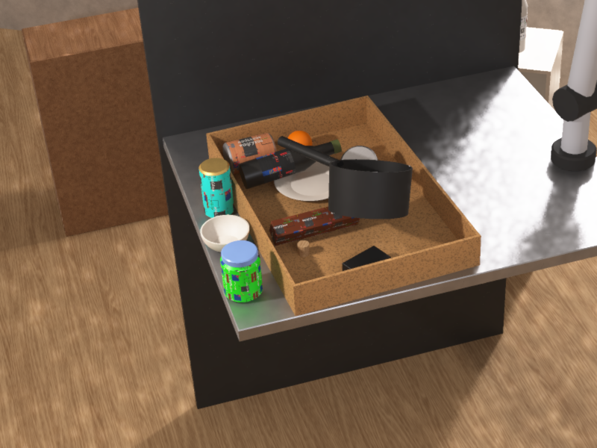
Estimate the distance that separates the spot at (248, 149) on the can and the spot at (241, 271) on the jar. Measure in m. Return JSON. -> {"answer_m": 0.46}
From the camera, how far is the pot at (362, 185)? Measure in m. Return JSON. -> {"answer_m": 2.47}
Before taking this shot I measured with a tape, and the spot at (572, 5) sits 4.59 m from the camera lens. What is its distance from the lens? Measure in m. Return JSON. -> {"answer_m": 4.59}
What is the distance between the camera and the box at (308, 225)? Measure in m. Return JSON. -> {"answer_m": 2.6}
